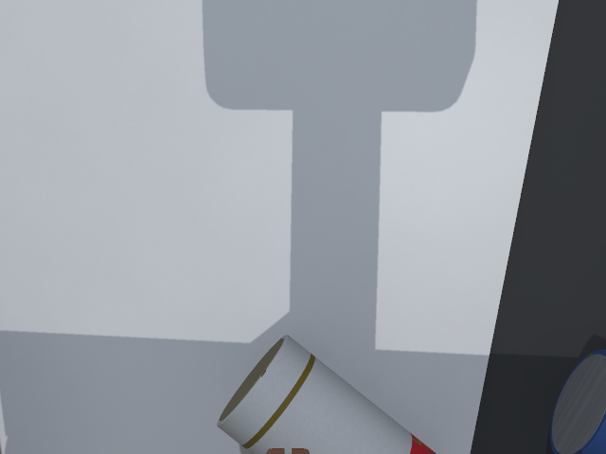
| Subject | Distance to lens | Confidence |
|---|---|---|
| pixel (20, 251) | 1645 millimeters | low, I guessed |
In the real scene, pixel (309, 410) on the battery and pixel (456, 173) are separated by 62 millimeters, point to point.
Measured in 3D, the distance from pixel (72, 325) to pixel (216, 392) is 41 millimeters.
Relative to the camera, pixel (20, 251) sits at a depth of 170 millimeters.
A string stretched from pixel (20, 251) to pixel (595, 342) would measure 143 millimeters.
